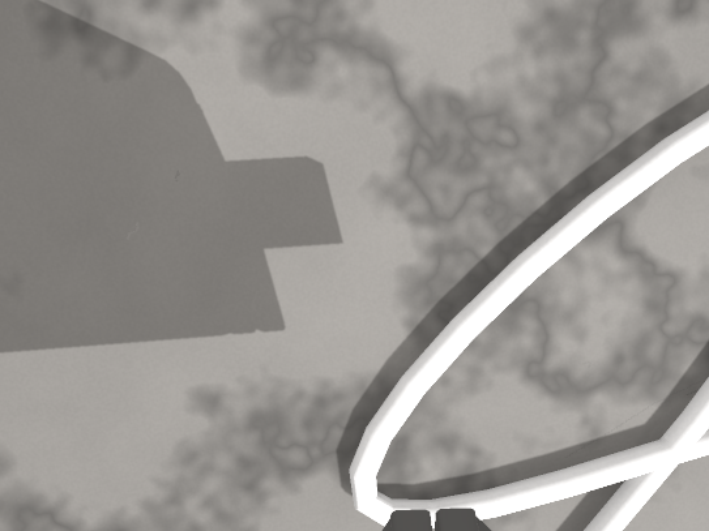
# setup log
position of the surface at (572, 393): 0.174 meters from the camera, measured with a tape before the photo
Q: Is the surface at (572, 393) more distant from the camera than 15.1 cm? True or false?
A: True.
